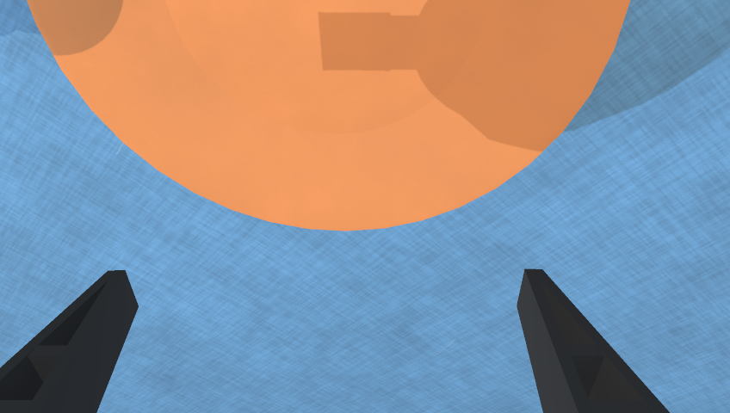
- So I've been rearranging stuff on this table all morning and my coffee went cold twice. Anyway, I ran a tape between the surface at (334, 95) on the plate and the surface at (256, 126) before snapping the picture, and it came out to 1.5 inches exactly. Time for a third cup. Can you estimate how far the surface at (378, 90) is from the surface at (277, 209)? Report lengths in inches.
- Approx. 2.9 inches
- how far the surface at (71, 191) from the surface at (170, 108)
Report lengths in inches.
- Approx. 3.5 inches
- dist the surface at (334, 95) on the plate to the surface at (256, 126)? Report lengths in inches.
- 1.5 inches
